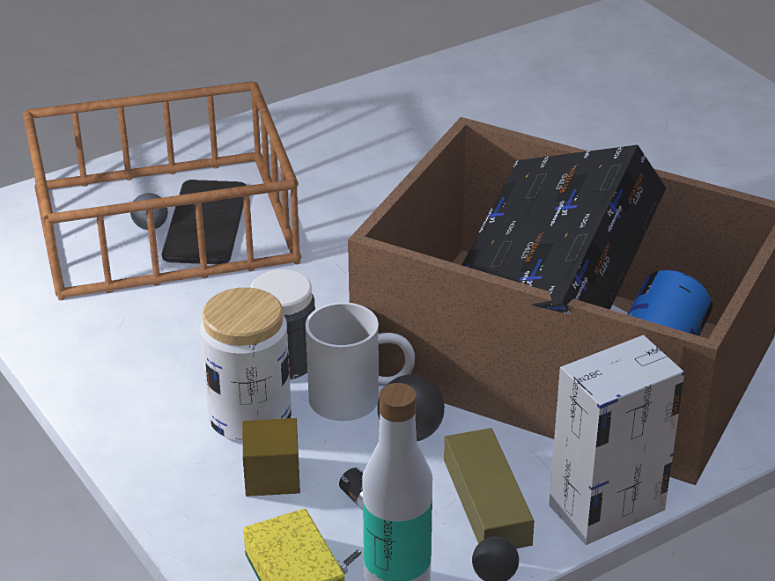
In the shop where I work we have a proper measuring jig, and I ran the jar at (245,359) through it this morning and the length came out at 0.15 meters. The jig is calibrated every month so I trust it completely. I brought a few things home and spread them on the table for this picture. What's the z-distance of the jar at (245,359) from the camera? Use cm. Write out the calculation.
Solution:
Actual size = 15.0 cm (from the question)
Edges: (239, 287), (251, 419)
Size in pixels = sqrt((251 - 239)**2 + (419 - 287)**2) = 133 px
Focal length ~ 1690 px
Depth = focal length * actual size / size in pixels = 1690 * 15.0 / 133 = 190.6 cm
